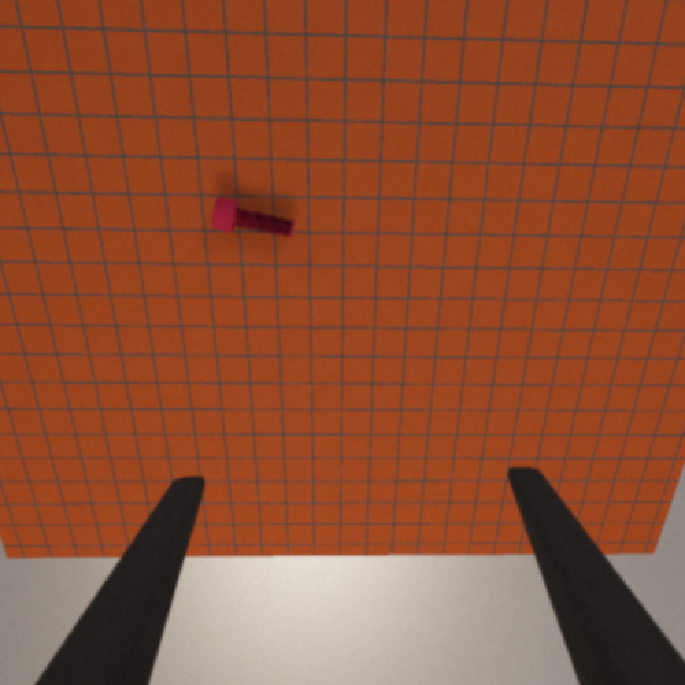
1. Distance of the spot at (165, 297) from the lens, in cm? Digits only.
29
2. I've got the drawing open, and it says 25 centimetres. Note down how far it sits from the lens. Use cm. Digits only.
25
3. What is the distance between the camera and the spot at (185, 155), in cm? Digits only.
22
